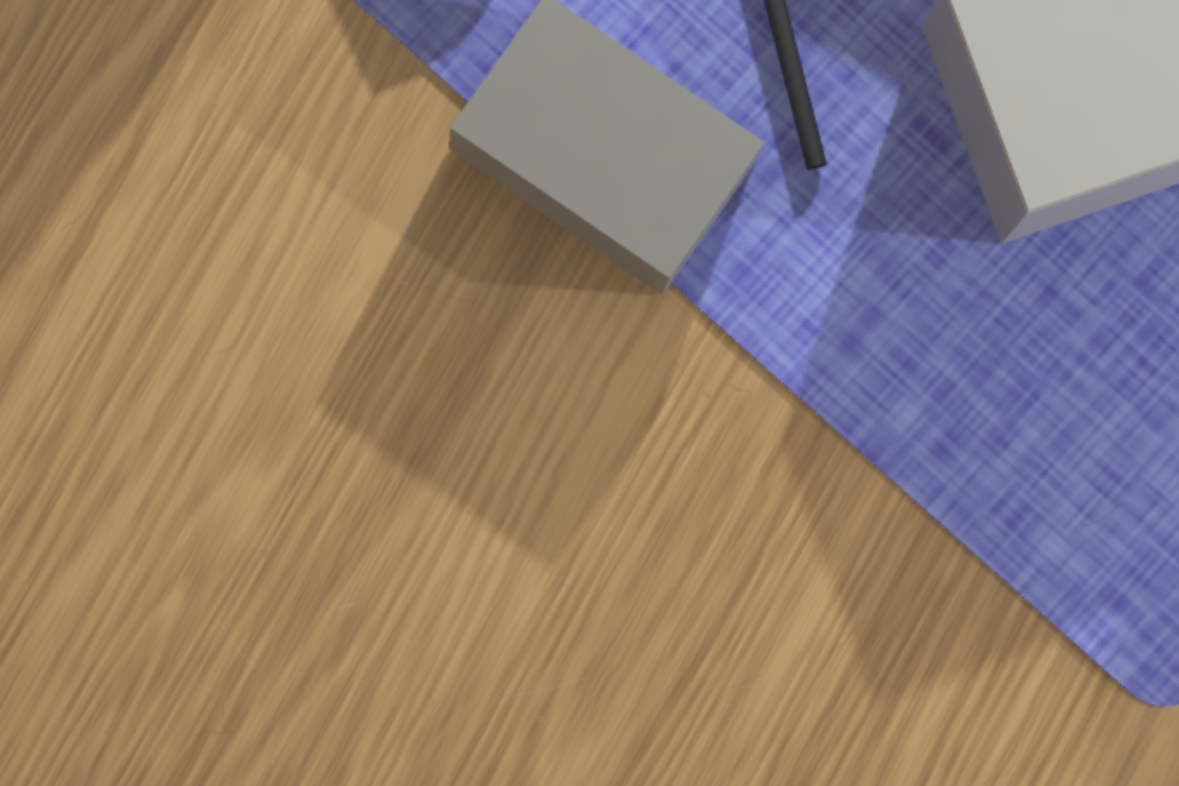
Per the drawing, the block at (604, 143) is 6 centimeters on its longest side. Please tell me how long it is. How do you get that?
Actual size = 6.0 cm (from the question)
So the length is 6.0 cm.
